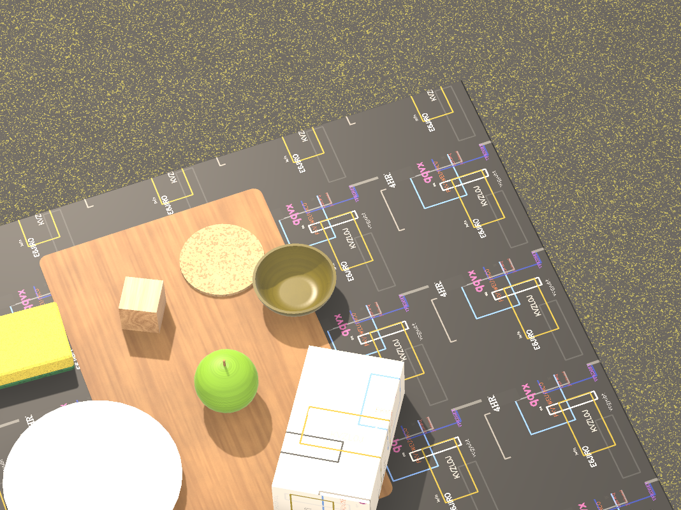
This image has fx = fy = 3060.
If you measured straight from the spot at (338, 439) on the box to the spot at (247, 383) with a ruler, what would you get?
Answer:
0.12 m.
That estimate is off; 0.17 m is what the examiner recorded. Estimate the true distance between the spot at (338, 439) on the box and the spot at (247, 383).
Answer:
0.17 m.
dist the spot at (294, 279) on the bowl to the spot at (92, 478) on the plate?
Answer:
0.44 m.
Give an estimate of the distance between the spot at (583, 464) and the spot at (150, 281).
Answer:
0.7 m.
